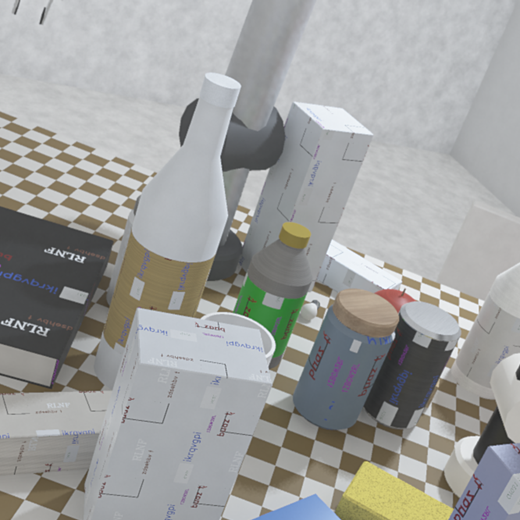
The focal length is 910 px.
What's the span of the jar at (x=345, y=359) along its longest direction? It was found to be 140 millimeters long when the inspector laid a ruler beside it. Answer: 140 millimeters
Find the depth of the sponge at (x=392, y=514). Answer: about 767 millimeters
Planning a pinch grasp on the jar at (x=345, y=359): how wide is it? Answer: about 67 millimeters
